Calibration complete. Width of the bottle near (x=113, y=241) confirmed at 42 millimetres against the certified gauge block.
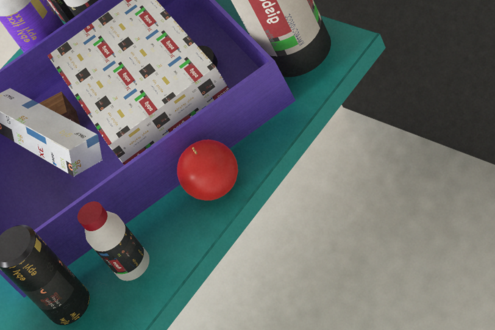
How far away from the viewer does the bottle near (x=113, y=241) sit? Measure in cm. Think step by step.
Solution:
Physical size ≈ 4.2 cm (from the question)
Opposite edges: (97, 252), (127, 227)
Size in the image = √((127 - 97)² + (252 - 227)²) = 39 px
Focal length ≈ 1070 px
Depth = focal length · physical size / size in the image = 1070 · 4.2 / 39 = 115.2 cm
